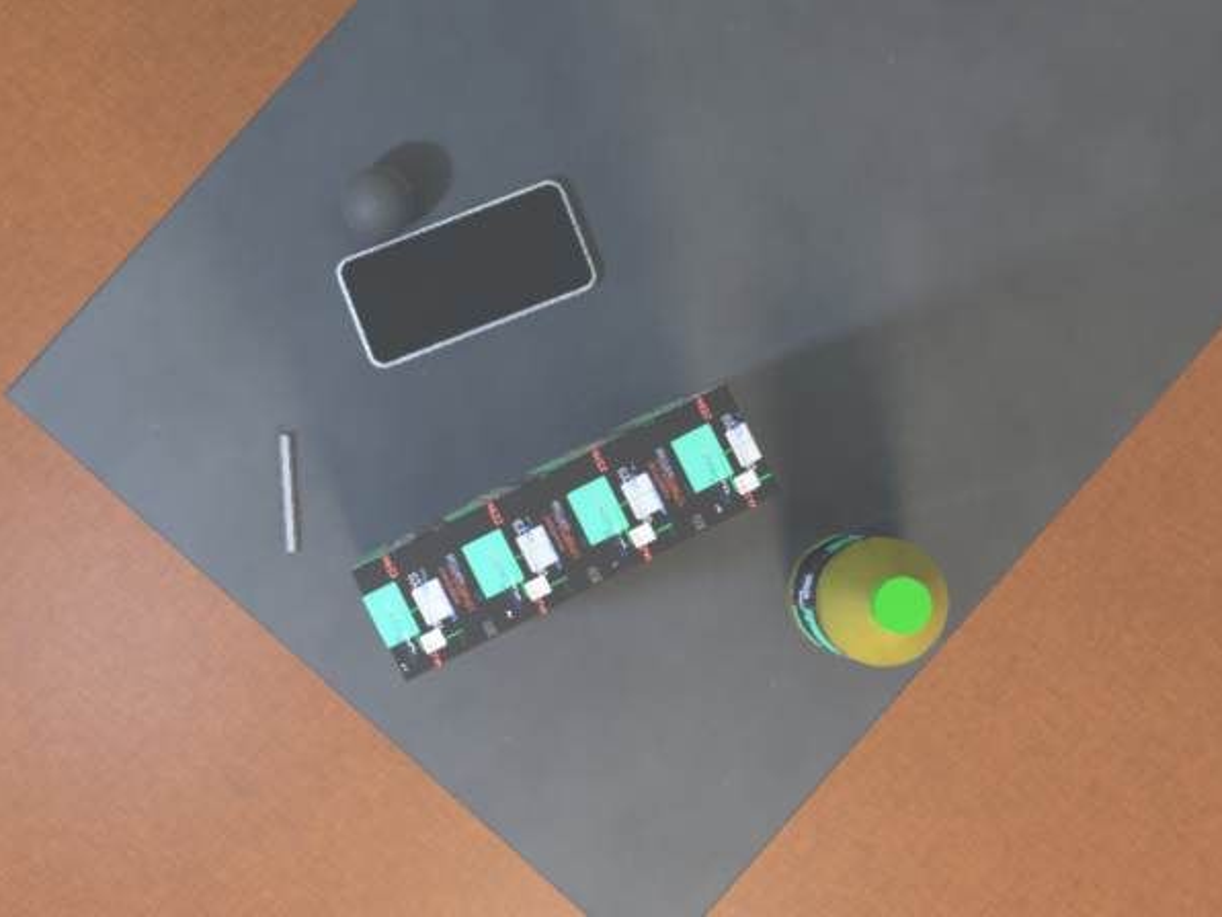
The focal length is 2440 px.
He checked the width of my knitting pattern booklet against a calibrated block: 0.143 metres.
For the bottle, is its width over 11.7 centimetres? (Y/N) N
